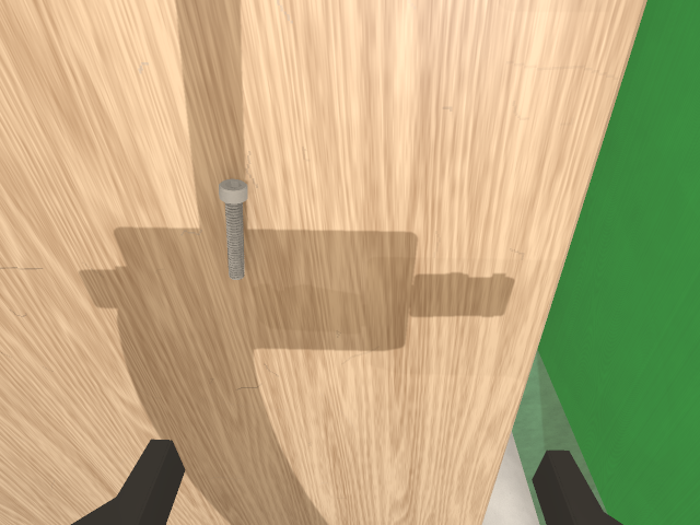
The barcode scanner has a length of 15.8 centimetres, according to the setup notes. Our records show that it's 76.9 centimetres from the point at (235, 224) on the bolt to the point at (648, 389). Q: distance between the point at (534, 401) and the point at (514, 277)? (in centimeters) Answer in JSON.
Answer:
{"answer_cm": 130.3}
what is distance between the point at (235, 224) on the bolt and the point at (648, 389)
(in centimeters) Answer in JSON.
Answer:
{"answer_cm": 76.9}
